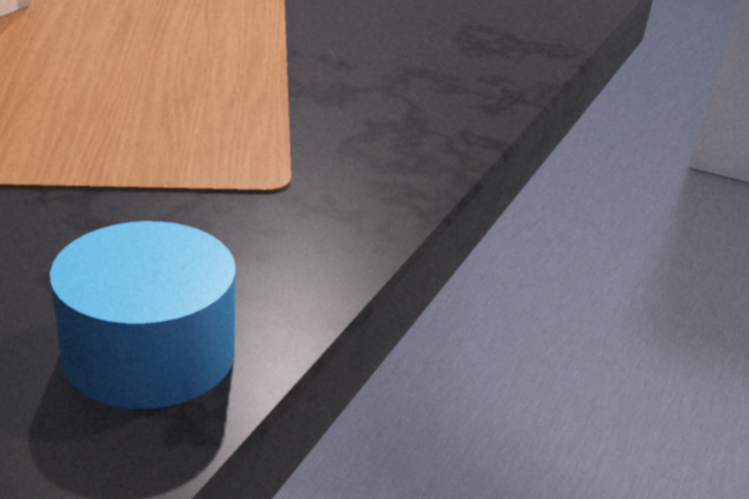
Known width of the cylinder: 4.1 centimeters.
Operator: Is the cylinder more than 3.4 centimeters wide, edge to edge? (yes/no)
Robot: yes
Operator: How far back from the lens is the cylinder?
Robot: 21.6 centimeters
